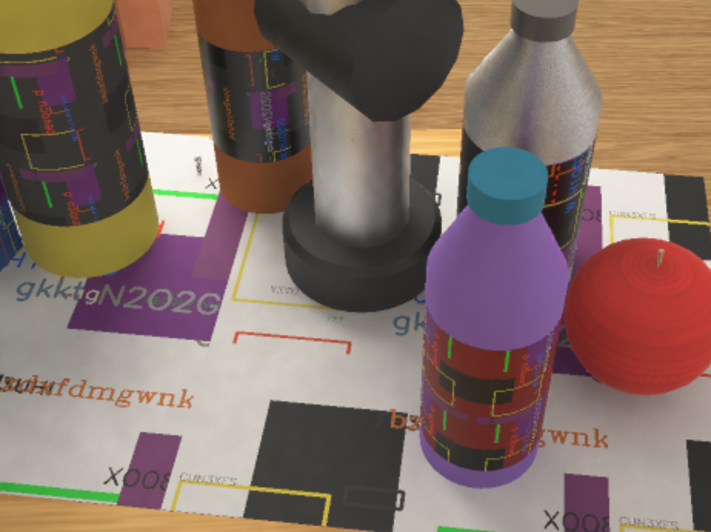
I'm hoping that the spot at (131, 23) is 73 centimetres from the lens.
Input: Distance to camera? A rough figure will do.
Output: 216 centimetres.
